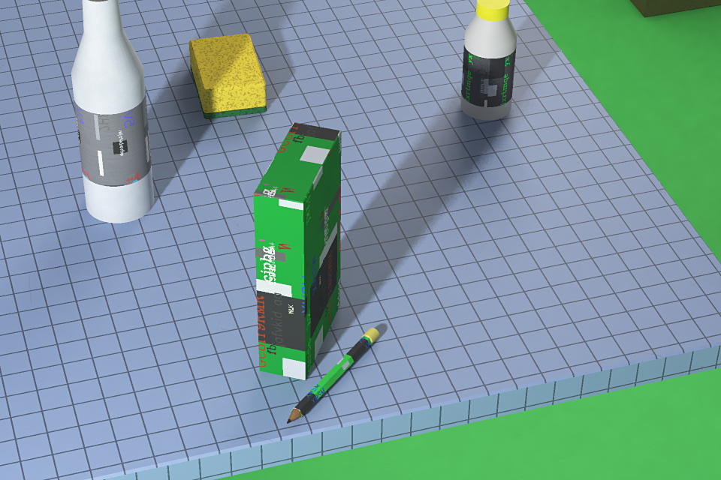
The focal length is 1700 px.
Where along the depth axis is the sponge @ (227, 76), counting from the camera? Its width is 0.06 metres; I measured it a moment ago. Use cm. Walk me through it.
True span ≈ 6.0 cm (given)
Opposite edges: (194, 80), (261, 72)
Apparent span = √((261 − 194)² + (80 − 72)²) = 67 px
Distance from the camera = focal length × true span ÷ apparent span = 1700 × 6.0 ÷ 67 = 152.2 cm
